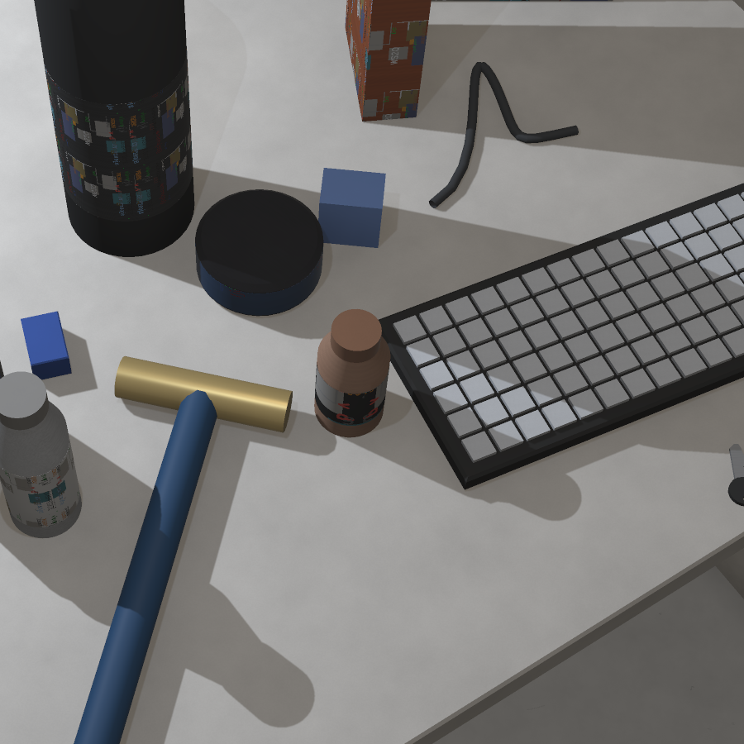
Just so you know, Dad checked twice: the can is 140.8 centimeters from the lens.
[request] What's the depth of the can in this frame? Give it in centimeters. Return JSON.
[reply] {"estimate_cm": 140.8}
